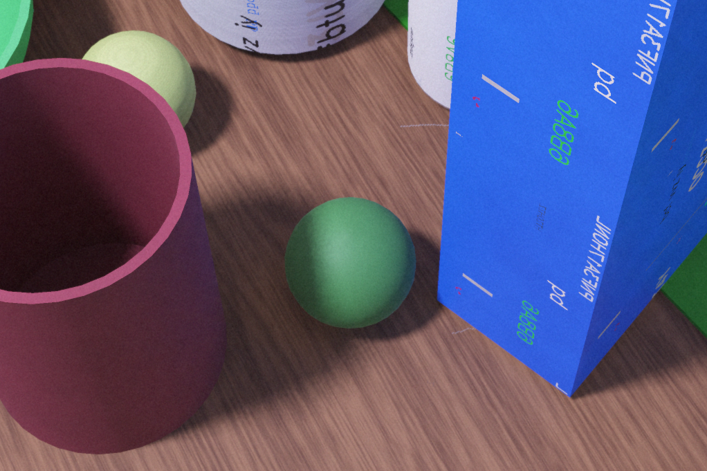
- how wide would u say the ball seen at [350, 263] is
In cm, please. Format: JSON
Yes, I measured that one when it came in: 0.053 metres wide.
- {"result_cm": 5.3}
